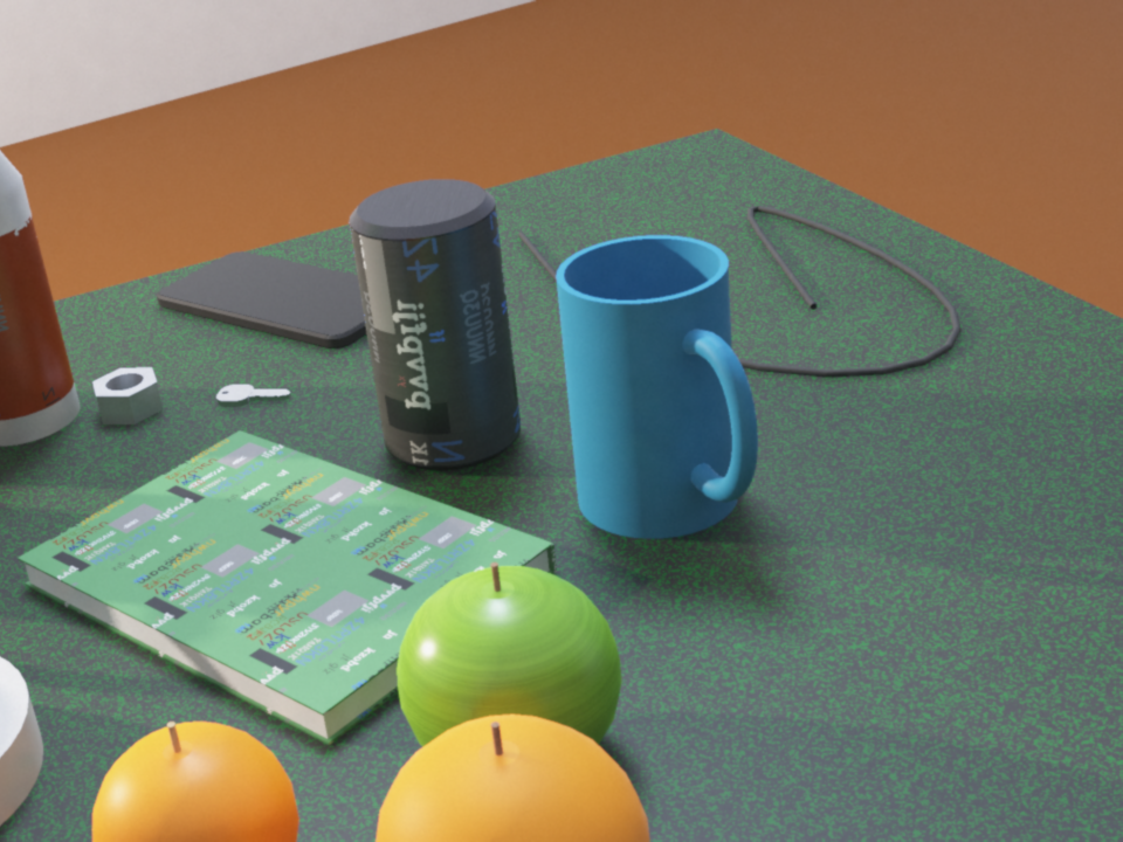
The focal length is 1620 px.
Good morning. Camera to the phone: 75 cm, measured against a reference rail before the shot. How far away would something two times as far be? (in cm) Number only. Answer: 150
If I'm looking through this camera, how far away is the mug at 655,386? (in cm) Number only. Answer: 51.1
